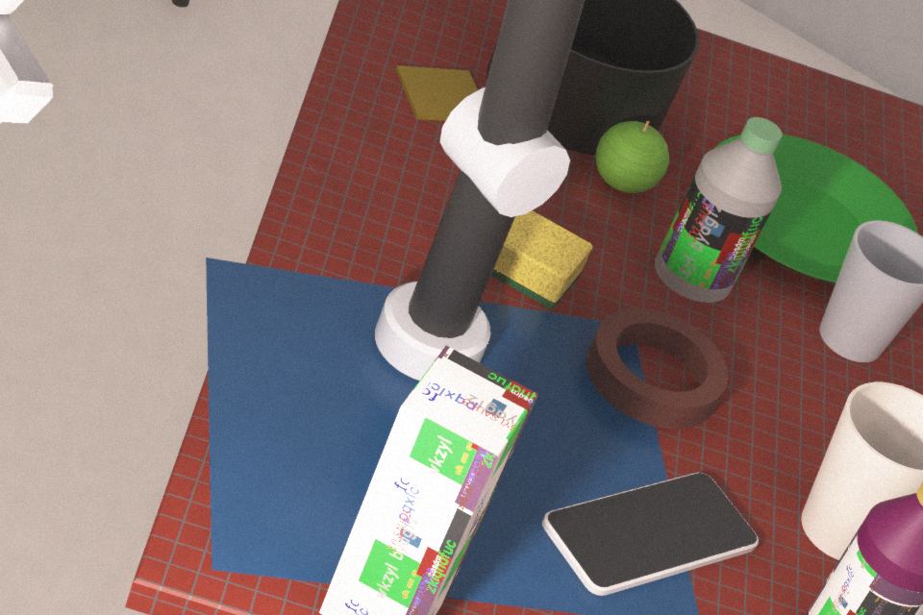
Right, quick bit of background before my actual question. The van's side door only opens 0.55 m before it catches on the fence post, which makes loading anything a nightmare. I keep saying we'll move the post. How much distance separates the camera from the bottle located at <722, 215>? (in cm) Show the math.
Actual size: about 6.6 cm
Endpoints: (688, 189), (762, 226)
Size in pixels = sqrt((762 - 688)^2 + (226 - 189)^2) = 83 px
Focal length: about 2150 px
Depth = focal length * actual size / size in pixels = 2150 * 6.6 / 83 = 171.0 cm
